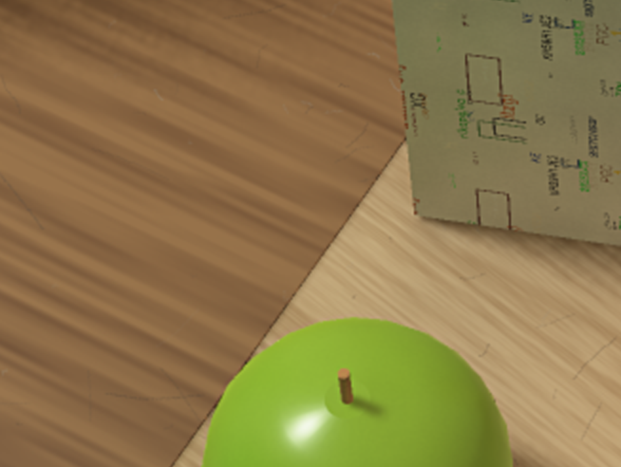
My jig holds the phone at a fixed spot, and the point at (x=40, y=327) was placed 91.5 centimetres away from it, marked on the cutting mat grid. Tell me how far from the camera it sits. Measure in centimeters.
91.5 centimetres
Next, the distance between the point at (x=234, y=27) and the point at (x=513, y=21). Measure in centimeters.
12.9 centimetres
